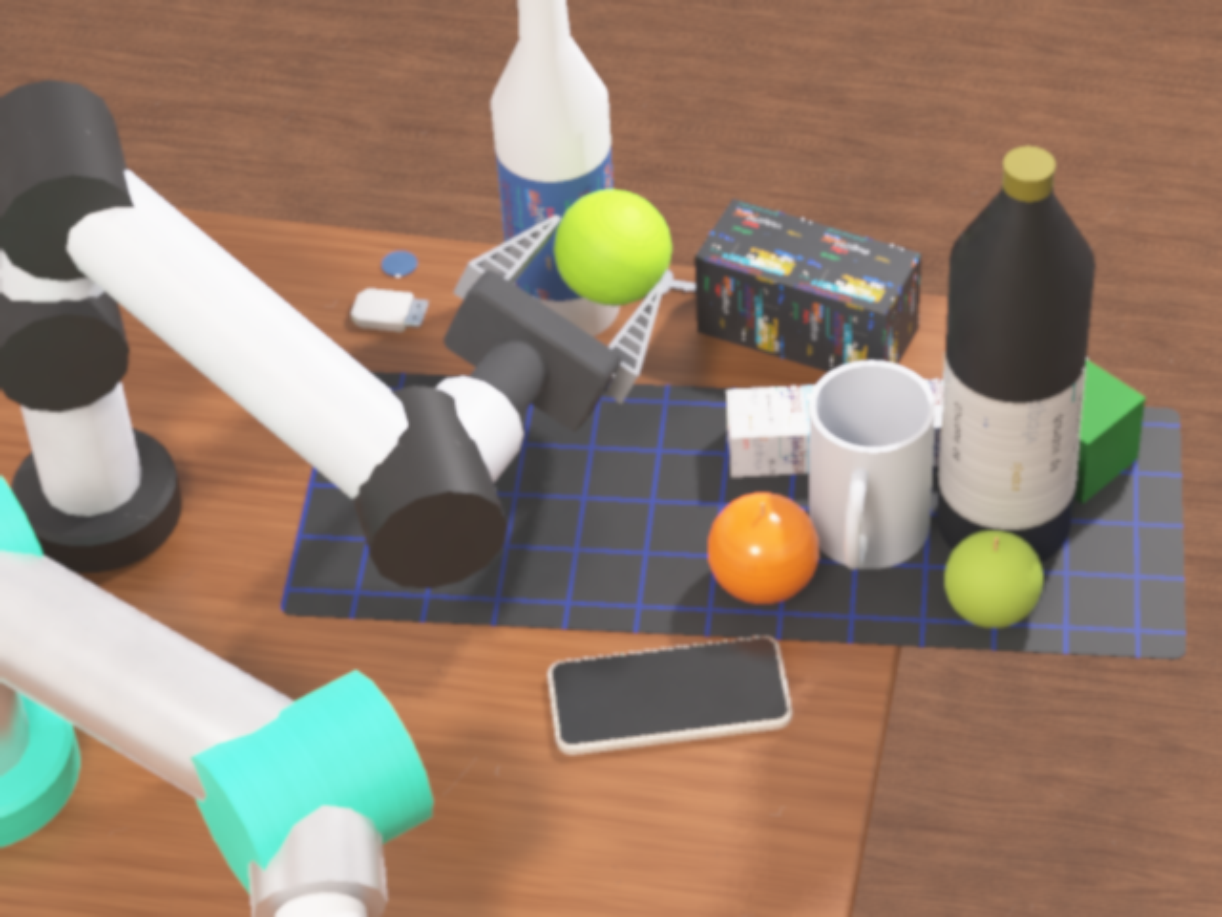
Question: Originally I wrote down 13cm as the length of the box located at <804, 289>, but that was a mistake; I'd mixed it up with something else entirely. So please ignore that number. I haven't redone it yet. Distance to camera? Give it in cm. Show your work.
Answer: Real span ≈ 15.8 cm
Edges: (696, 260), (918, 325)
Span in pixels = √((918 − 696)² + (325 − 260)²) = 231 px
Focal length ≈ 3100 px
Distance from the camera = focal length × real span / span in pixels = 3100 × 15.8 / 231 = 212.0 cm
